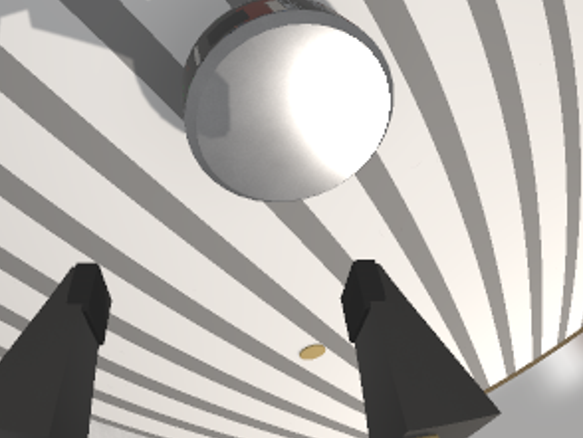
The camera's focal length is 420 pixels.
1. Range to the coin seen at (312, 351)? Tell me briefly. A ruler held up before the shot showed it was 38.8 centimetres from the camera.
That's given as 38.8 centimetres.
